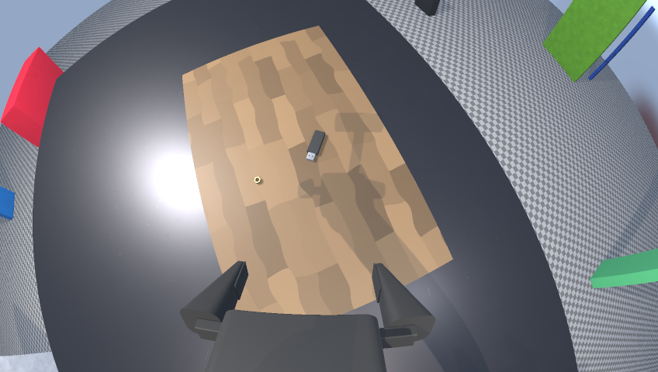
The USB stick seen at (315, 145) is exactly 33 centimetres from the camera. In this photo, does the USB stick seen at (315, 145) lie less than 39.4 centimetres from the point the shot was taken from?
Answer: Yes
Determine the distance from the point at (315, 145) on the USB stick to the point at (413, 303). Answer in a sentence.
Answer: A string stretched from the point at (315, 145) on the USB stick to the point at (413, 303) would measure 26.8 centimetres.
